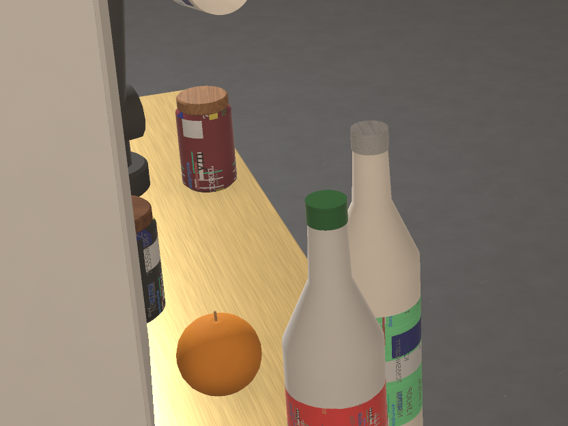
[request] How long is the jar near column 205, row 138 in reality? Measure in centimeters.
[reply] The overall length of the jar near column 205, row 138 works out to 13 centimetres.
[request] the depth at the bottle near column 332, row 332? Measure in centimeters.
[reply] The depth of the bottle near column 332, row 332 is 95.1 centimetres.
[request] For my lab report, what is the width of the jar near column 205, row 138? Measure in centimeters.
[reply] The physical width of the jar near column 205, row 138 comes out to 6.7 centimetres.
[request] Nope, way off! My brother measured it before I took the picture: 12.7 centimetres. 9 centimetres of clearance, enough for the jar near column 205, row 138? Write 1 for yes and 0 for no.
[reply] 0
